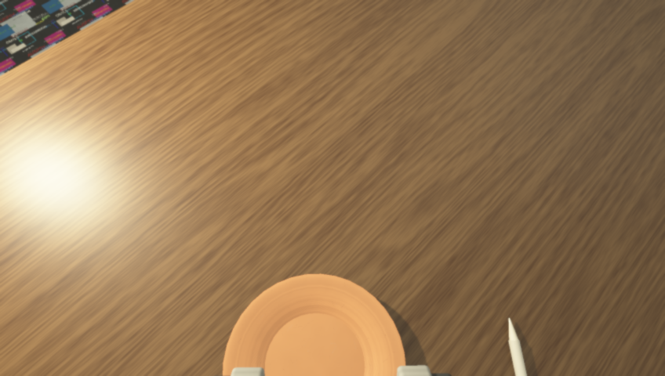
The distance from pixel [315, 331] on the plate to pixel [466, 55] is 0.41 m.
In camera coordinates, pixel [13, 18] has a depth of 1.46 m.
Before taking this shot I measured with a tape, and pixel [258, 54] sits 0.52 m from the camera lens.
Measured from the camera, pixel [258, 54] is 0.52 m away.
